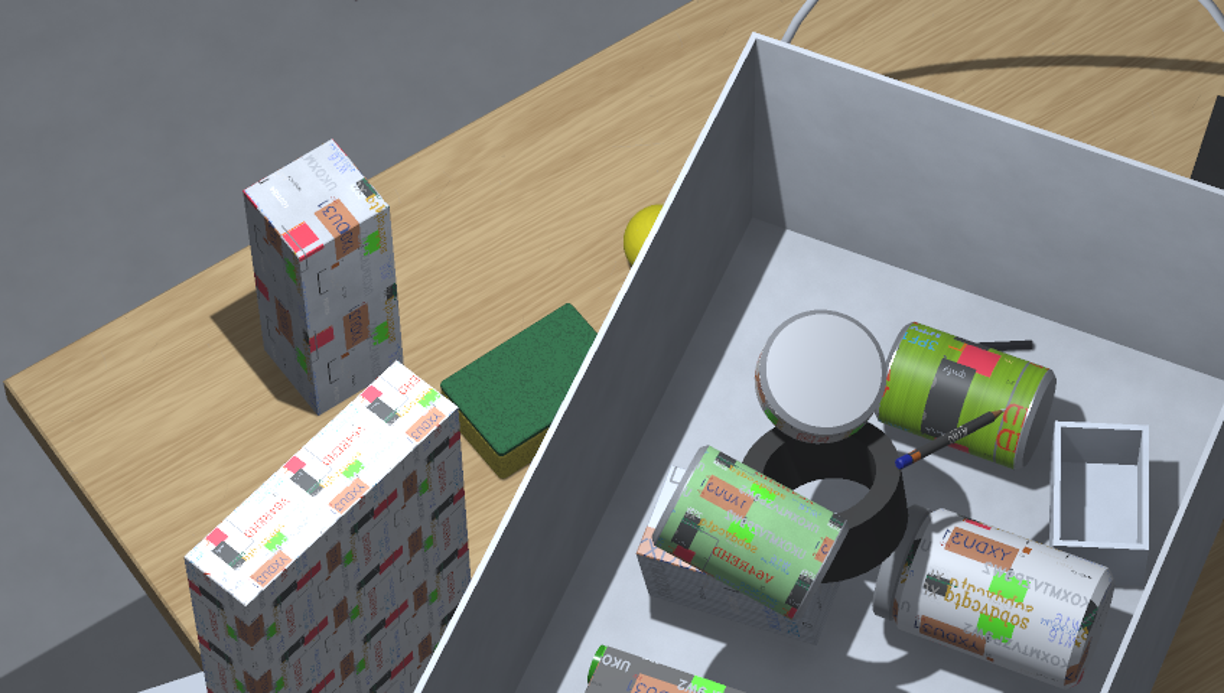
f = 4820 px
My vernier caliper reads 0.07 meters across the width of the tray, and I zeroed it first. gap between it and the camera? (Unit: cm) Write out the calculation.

Actual span: about 7.0 cm (your figure)
Opposite edges: (1050, 503), (1148, 503)
Span in the image = 1148 - 1050 = 98 px
Distance from the camera = focal length * actual span / span in the image = 4820 * 7.0 / 98 = 344.3 cm
